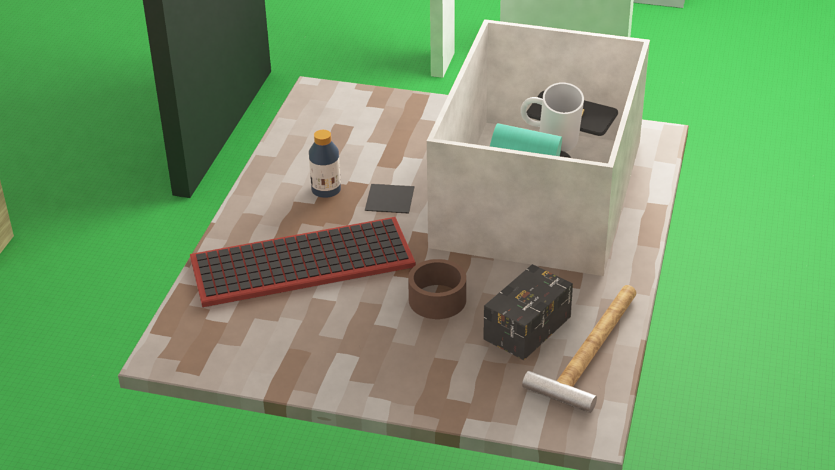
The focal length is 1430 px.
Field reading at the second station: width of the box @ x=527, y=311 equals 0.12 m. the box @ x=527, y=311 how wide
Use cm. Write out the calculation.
True span ≈ 12.0 cm (from the question)
So the width is 12.0 cm.
